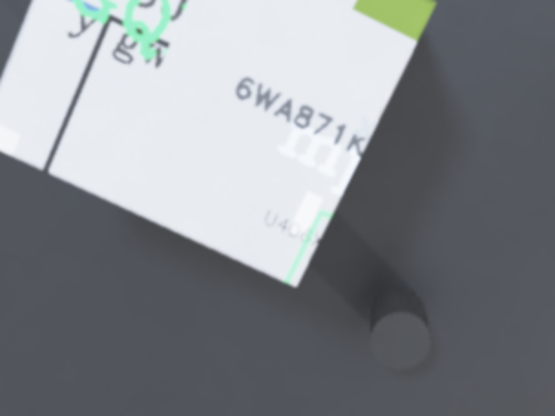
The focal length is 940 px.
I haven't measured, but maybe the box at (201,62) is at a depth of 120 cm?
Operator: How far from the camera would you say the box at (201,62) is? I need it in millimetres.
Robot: 188mm
